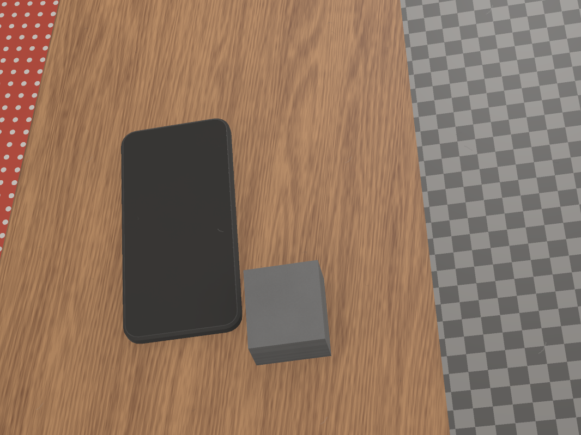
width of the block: 45 millimetres
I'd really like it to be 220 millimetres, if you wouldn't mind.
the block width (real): 45 millimetres
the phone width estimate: 71 millimetres
